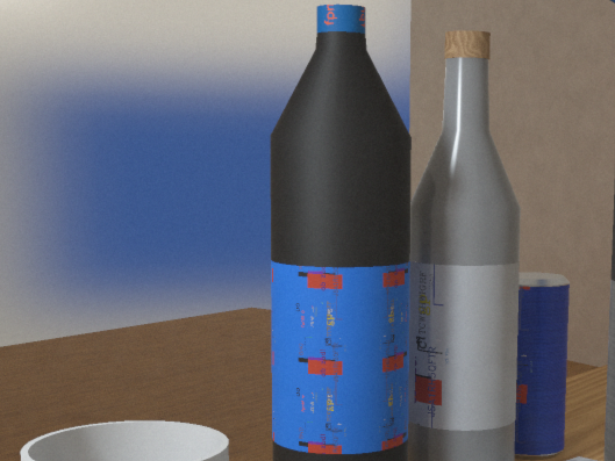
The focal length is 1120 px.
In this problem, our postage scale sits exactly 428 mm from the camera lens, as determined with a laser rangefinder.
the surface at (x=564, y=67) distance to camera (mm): 5096
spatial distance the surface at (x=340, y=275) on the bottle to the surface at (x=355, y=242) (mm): 22
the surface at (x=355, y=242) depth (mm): 668
